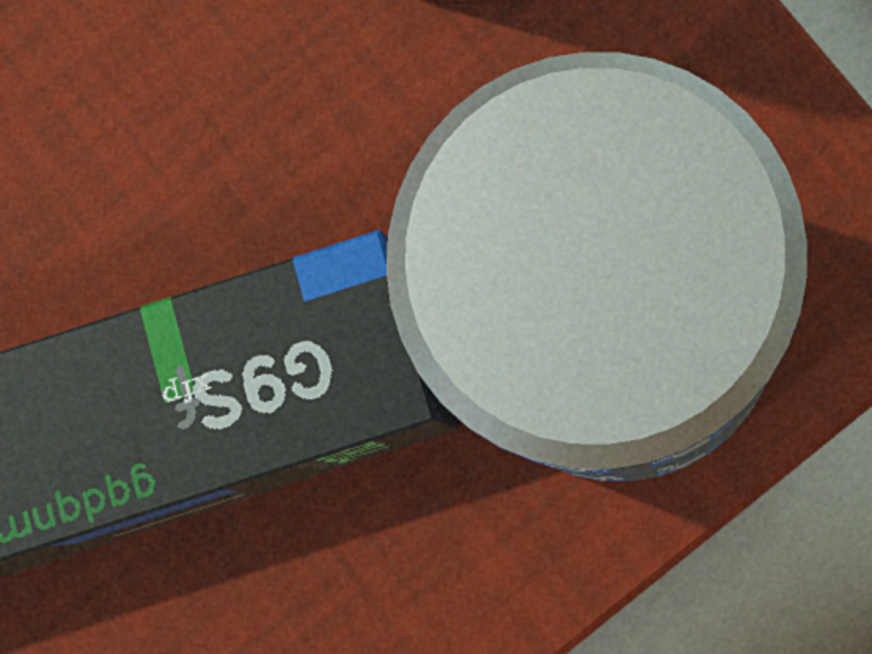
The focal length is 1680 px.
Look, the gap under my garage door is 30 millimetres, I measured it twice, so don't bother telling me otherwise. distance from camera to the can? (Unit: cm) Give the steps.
Physical span ≈ 7.3 cm
Edges: (402, 183), (790, 338)
Span in pixels = √((790 - 402)² + (338 - 183)²) = 418 px
Depth = focal length · physical span / span in pixels = 1680 · 7.3 / 418 = 29.3 cm
